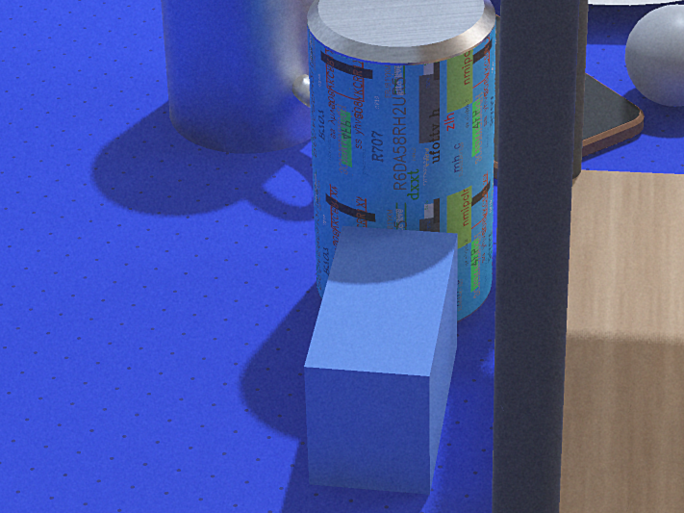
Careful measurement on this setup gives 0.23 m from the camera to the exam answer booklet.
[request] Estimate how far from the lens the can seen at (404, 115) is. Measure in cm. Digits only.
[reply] 76.7
